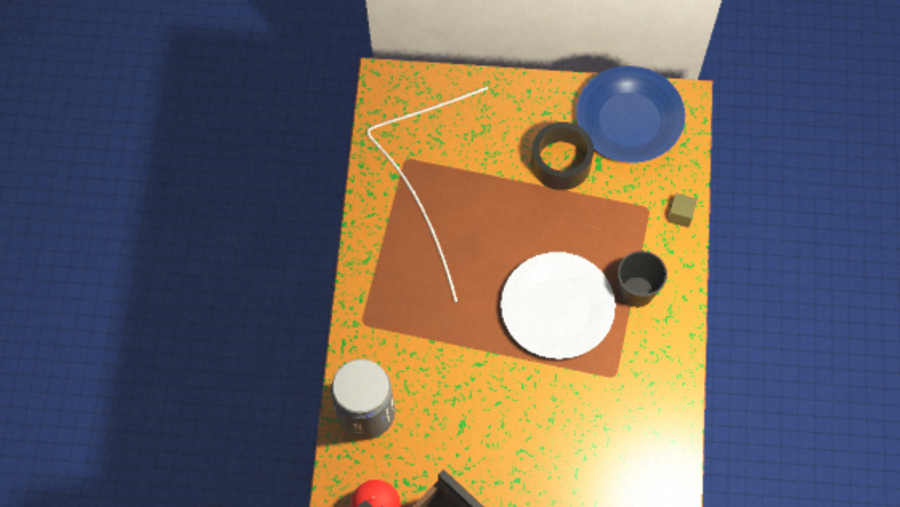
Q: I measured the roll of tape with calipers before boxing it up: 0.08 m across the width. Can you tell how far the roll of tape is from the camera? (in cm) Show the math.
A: Actual size = 8.0 cm (given)
Opposite edges: (531, 156), (592, 156)
Size in pixels = 592 - 531 = 61 px
Focal length ≈ 1380 px
Depth = focal length · actual size / size in pixels = 1380 · 8.0 / 61 = 181.0 cm
